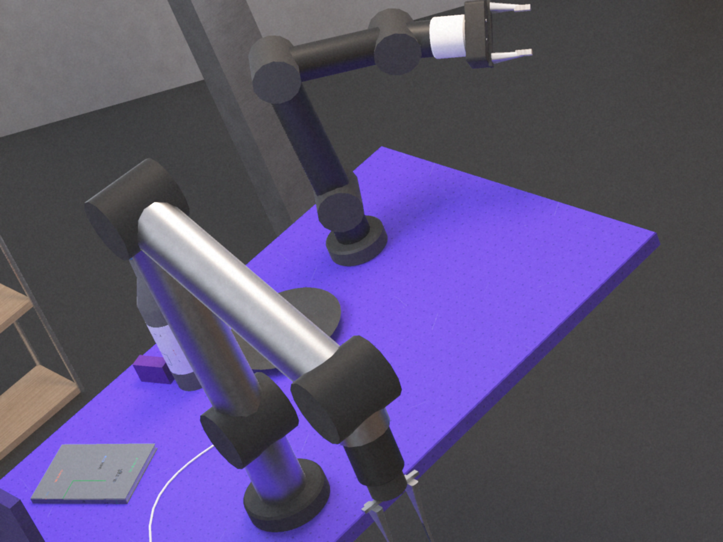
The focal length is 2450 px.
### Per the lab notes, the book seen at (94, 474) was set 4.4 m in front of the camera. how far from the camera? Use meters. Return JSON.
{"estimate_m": 4.4}

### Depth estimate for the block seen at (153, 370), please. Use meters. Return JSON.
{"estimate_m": 4.5}

